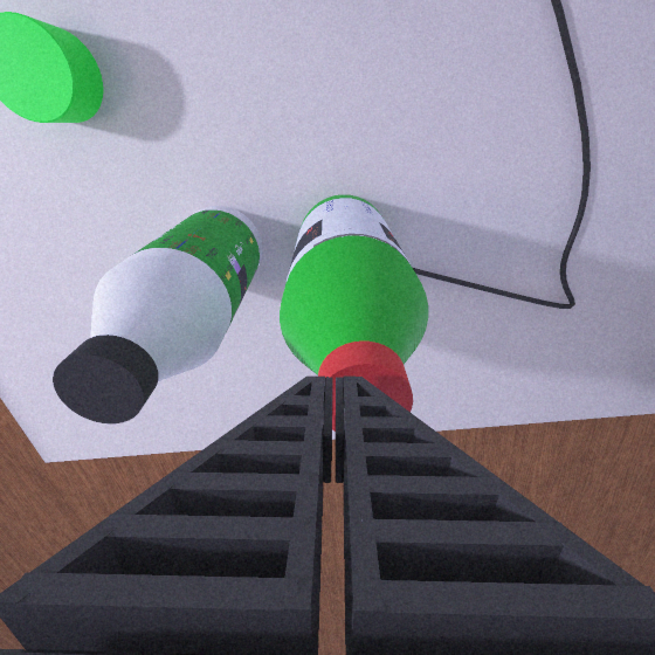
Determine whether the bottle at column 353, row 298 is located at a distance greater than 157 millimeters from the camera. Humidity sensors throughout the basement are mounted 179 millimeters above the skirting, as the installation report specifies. no
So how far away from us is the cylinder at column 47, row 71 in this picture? ~199 millimeters
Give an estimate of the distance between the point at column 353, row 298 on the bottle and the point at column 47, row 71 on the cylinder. ~216 millimeters
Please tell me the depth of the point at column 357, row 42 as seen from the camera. ~218 millimeters
